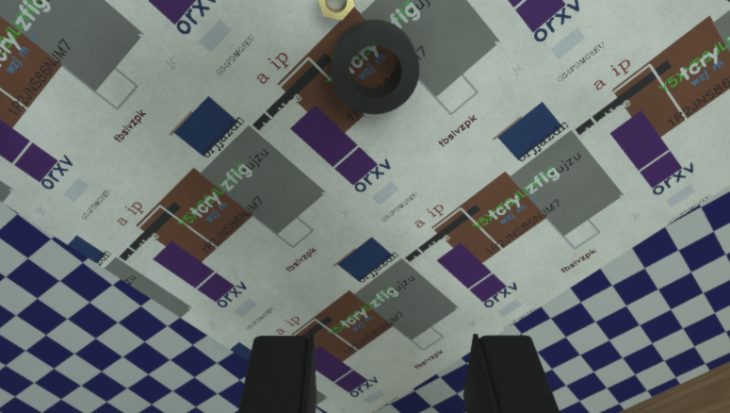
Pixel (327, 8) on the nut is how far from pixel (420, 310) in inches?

10 inches.

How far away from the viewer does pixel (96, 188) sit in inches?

15 inches.

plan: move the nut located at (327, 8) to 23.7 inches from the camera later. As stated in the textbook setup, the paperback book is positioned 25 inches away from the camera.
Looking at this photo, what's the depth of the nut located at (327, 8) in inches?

12.3 inches.

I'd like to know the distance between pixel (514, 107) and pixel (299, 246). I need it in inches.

7.3 inches.

